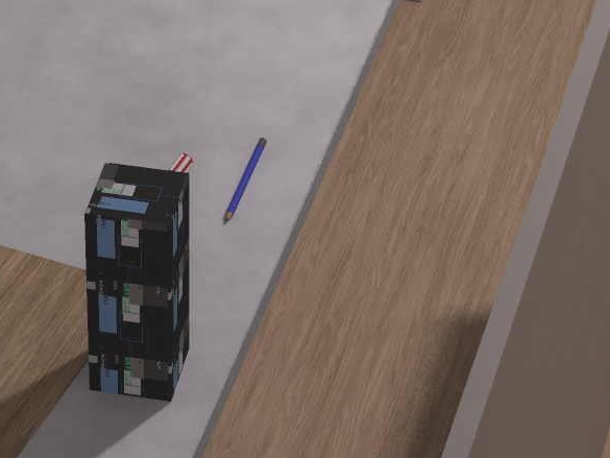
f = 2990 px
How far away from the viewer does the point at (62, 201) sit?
Roughly 9.2 ft
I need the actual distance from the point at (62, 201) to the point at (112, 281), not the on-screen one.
Roughly 1 ft
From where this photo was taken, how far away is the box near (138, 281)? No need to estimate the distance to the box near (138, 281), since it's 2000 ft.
I think there's been a mix-up: it looks like 8.2 ft, not 2000 ft.
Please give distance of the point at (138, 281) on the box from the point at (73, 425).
Roughly 0.5 ft
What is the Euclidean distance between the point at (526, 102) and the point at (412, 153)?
Roughly 0.7 ft
